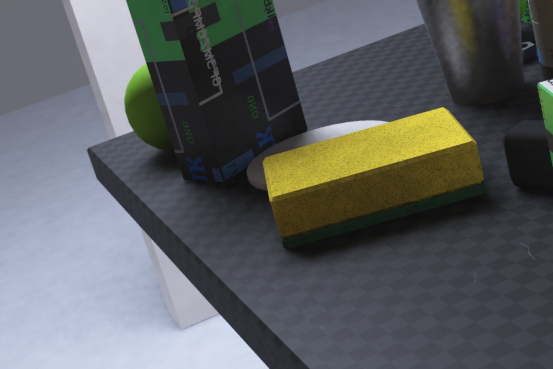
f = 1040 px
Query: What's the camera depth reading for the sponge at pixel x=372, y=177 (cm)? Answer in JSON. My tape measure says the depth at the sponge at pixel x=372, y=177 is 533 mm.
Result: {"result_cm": 53.3}
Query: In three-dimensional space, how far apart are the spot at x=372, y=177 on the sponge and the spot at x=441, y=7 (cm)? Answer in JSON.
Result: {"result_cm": 17}
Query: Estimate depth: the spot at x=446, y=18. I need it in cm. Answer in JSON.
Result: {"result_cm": 65.5}
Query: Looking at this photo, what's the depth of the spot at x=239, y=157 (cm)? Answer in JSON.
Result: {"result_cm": 68.1}
